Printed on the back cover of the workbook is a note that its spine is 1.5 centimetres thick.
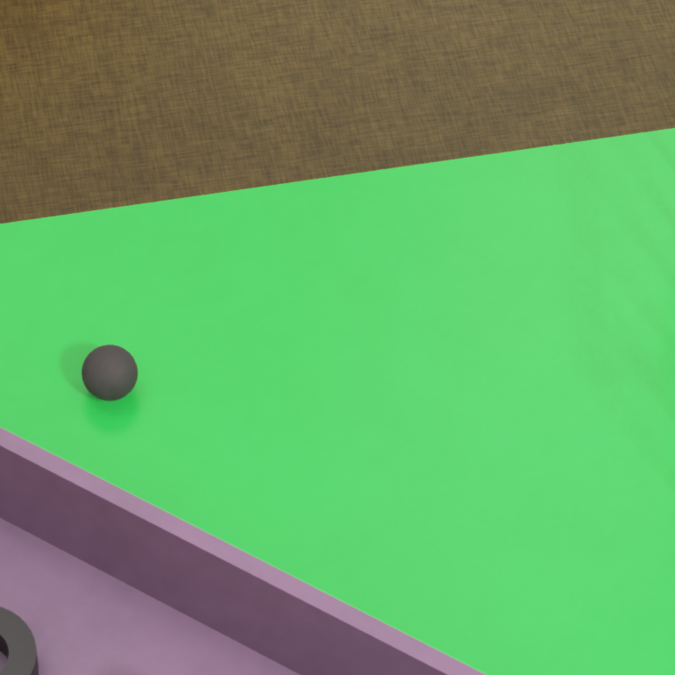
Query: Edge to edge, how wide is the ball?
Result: 3 centimetres
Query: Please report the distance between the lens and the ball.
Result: 133 centimetres
